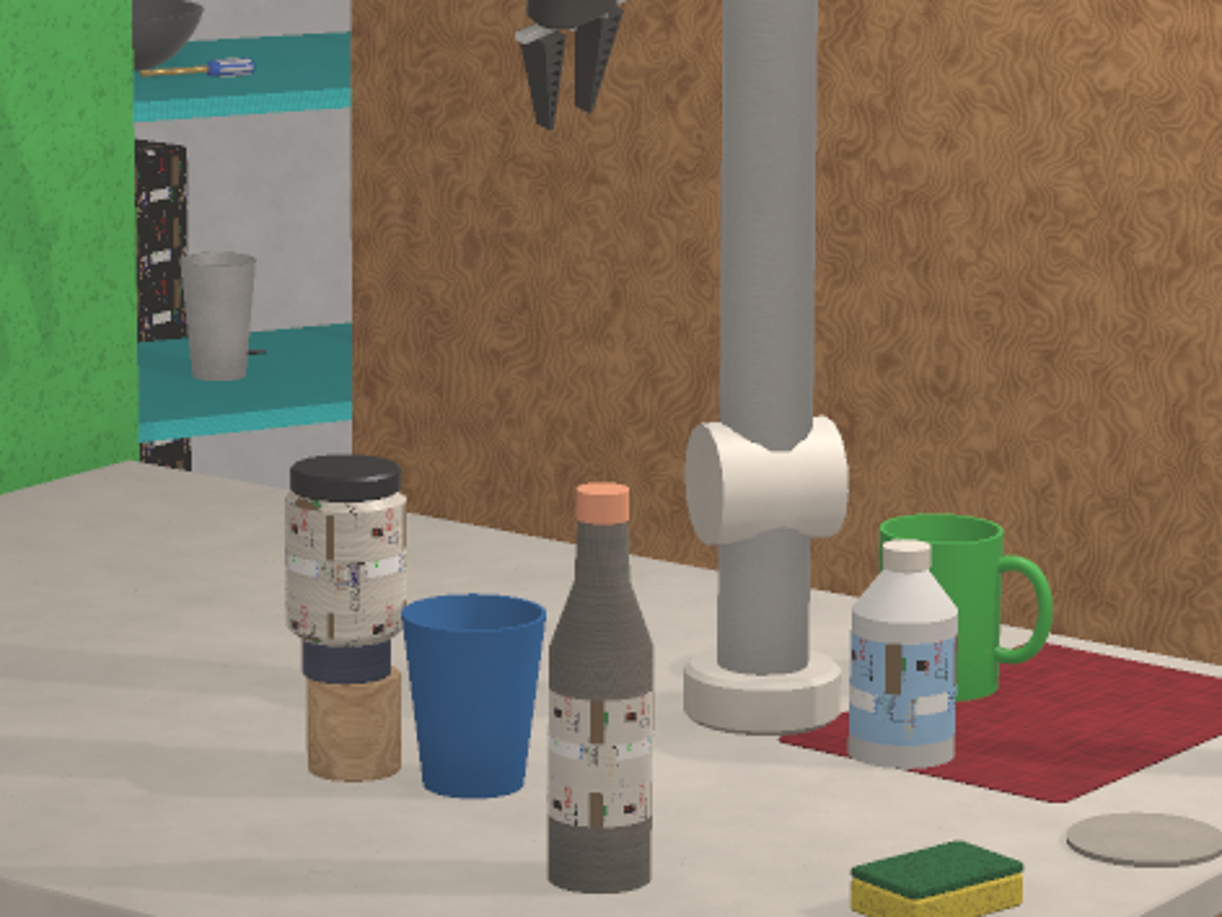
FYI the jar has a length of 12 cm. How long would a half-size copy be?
That would be 6 cm.

